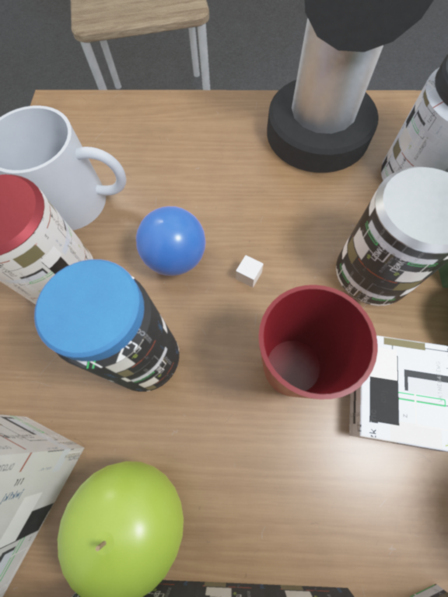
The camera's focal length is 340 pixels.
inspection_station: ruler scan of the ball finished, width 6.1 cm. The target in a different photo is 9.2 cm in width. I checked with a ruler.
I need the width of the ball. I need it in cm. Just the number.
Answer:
6.1
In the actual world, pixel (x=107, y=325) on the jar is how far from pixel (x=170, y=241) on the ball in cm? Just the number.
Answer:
13
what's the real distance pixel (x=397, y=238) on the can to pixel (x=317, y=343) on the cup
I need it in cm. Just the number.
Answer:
10.9
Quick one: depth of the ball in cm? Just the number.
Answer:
29.2
